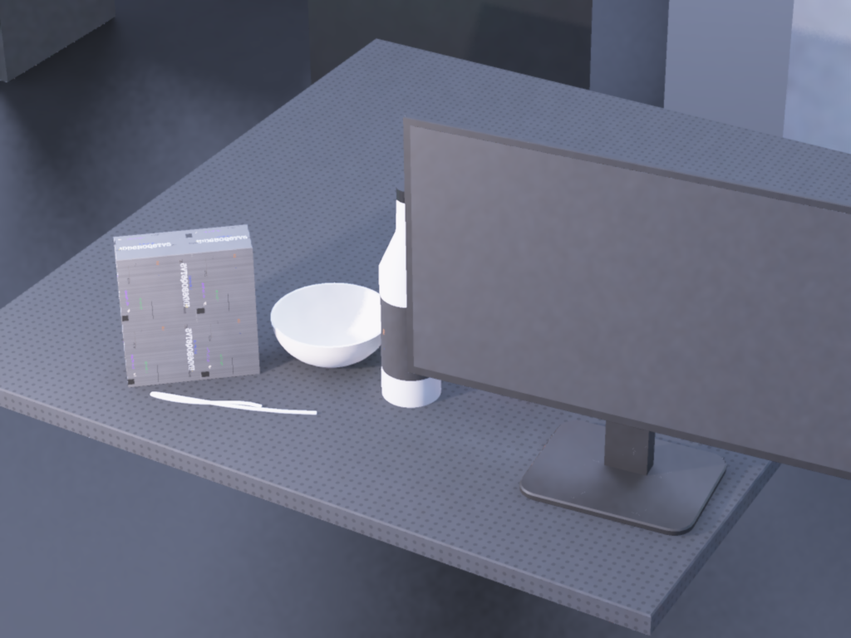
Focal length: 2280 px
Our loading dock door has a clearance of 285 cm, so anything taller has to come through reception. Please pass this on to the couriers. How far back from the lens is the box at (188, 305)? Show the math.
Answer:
Physical size ≈ 17.2 cm
Edges: (120, 312), (255, 299)
Size in pixels = √((255 - 120)² + (312 - 299)²) = 136 px
Depth = focal length · physical size / size in pixels = 2280 · 17.2 / 136 = 288.4 cm
